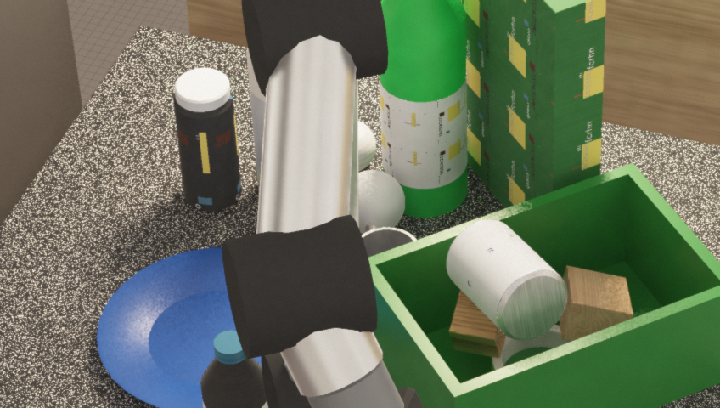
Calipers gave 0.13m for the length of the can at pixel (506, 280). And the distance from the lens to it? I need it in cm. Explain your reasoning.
Real span ≈ 13.0 cm (given)
Endpoints: (460, 232), (553, 326)
Apparent span = √((553 − 460)² + (326 − 232)²) = 132 px
Focal length ≈ 2560 px
Depth = focal length × real span / apparent span = 2560 × 13.0 / 132 = 252.1 cm
